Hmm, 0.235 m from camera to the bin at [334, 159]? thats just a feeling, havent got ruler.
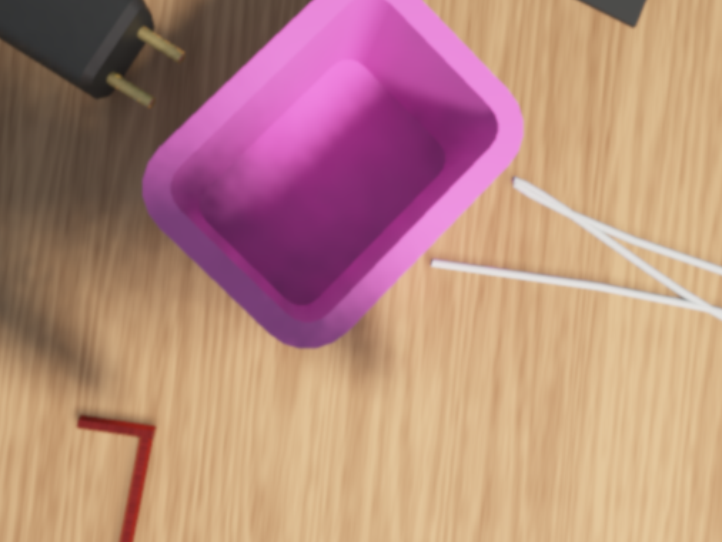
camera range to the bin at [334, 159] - 0.213 m
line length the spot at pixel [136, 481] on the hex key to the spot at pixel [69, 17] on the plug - 0.158 m
